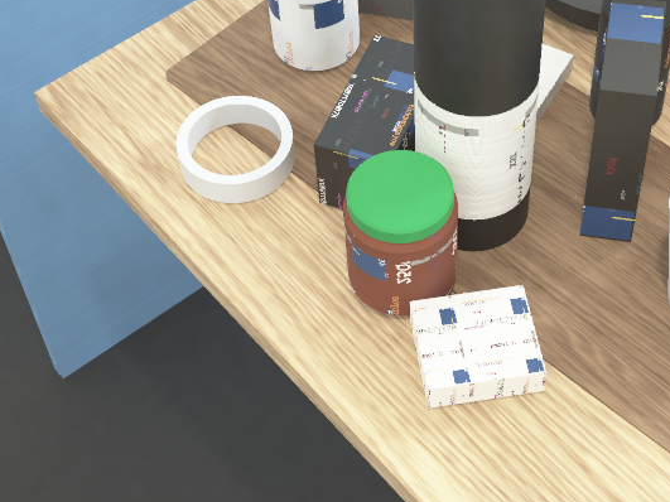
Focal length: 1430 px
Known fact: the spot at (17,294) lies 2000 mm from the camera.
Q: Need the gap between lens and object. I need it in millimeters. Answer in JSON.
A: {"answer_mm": 2000}
